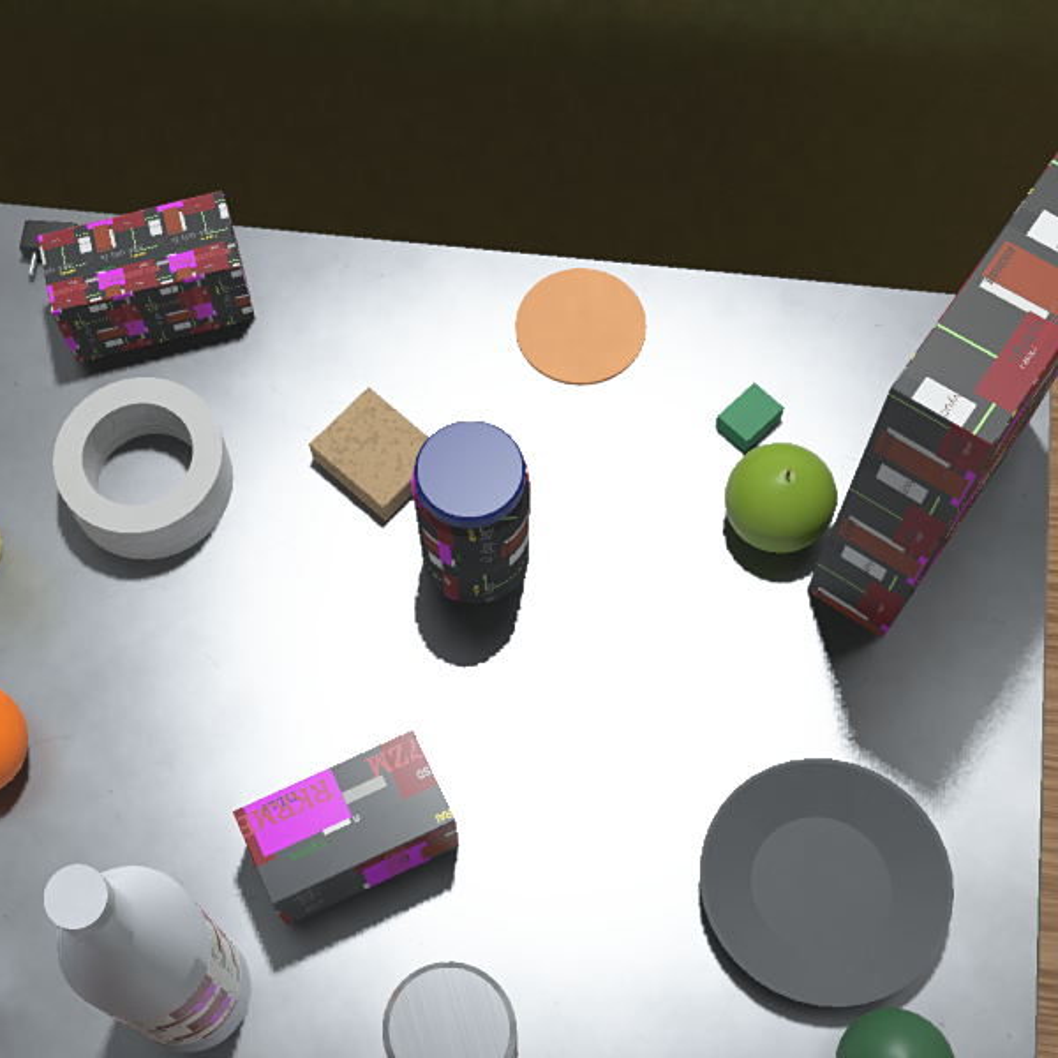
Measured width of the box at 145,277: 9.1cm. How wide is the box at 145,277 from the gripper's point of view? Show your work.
Real size ≈ 9.1 cm (from the question)
There's nothing to calculate: the width is 9.1 cm.
